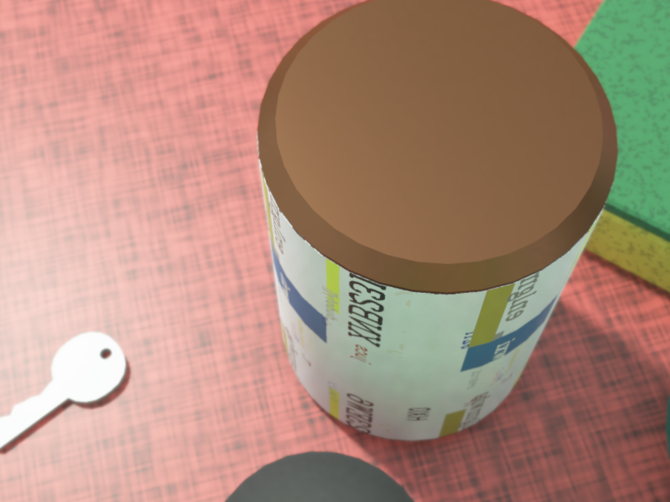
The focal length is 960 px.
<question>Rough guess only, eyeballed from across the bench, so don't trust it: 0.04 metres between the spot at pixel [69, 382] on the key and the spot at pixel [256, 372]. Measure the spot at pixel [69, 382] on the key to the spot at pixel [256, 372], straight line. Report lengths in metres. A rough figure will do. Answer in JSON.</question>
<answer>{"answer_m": 0.05}</answer>
